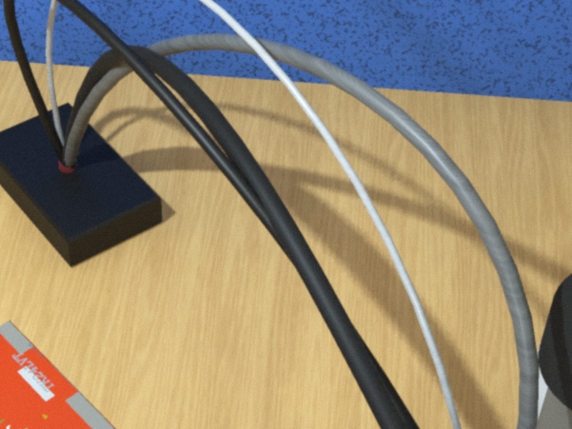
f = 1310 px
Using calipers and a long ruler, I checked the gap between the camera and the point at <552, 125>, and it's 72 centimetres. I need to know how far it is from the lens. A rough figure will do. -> 72 centimetres
